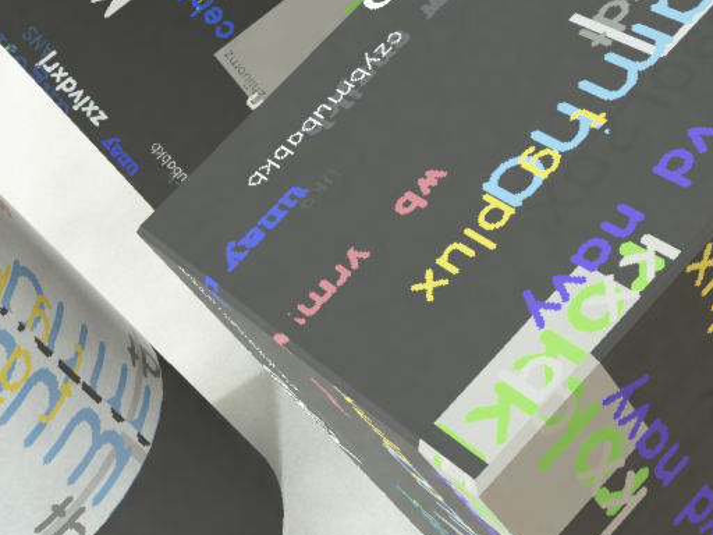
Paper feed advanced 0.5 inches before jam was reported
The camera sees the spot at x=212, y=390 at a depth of 14.9 inches.
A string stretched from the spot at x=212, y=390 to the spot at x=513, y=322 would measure 8.9 inches.
